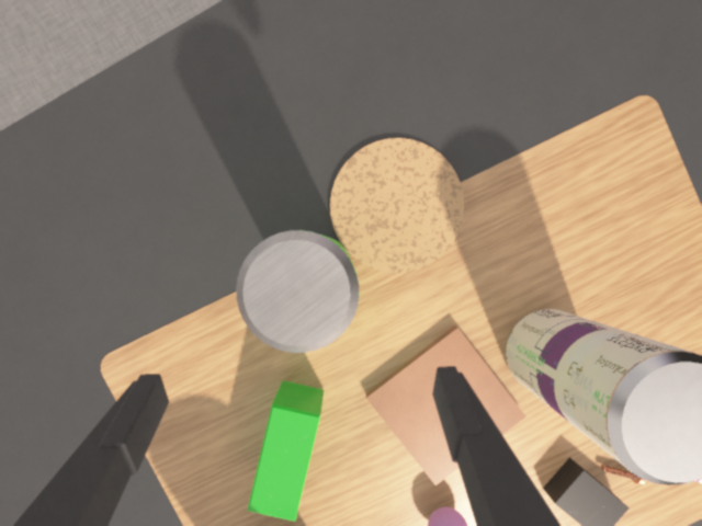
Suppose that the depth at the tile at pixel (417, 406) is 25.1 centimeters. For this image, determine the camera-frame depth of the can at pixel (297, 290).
Approx. 13.7 centimeters
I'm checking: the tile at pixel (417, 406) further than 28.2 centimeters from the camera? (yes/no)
No
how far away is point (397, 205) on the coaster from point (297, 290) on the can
Approx. 13.1 centimeters
